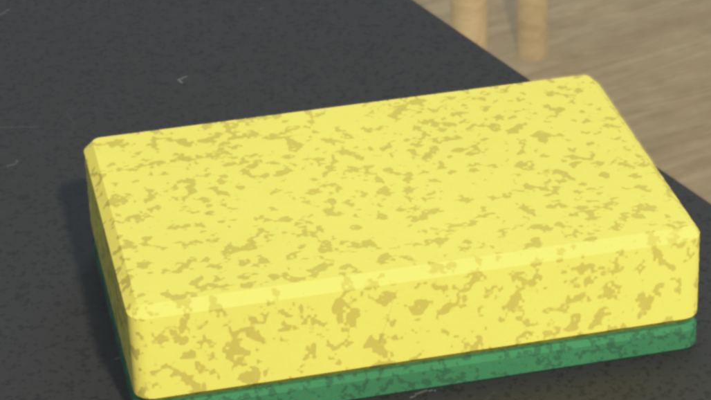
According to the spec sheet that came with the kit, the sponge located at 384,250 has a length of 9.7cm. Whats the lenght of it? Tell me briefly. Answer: 9.7cm end to end.
